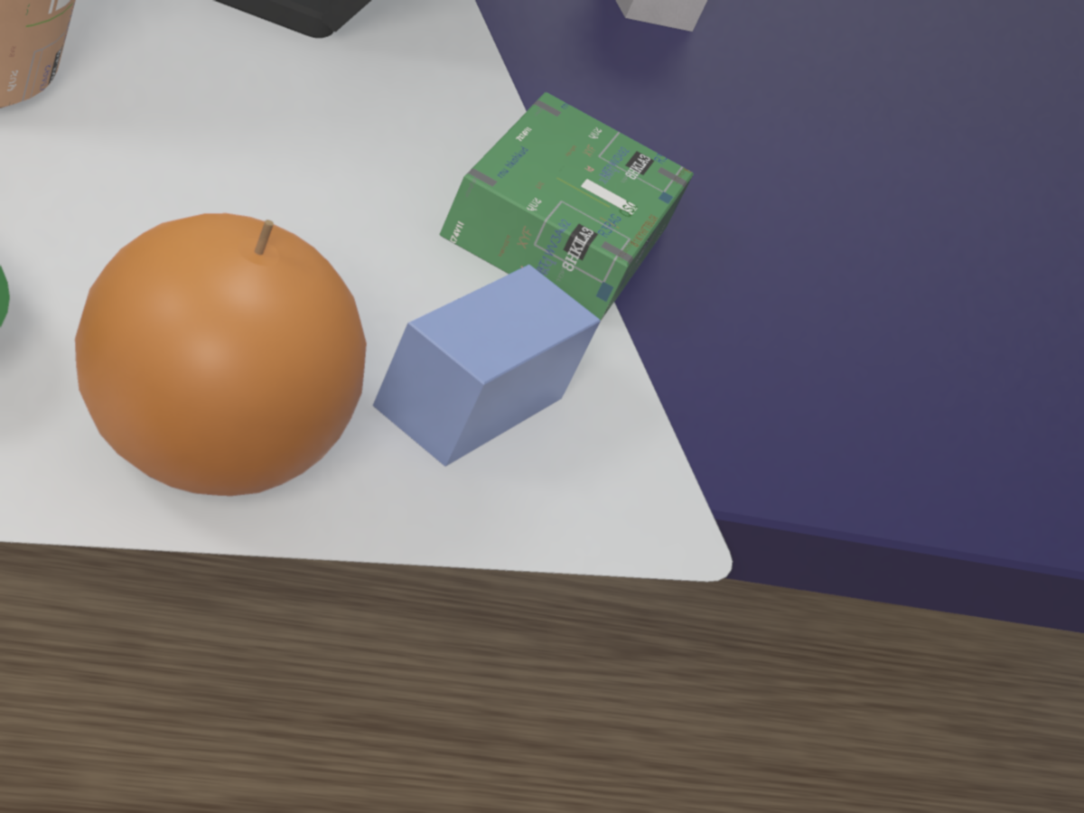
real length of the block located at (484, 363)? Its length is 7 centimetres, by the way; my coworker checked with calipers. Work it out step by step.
True size = 7.0 cm (as stated)
So the length is 7.0 cm.
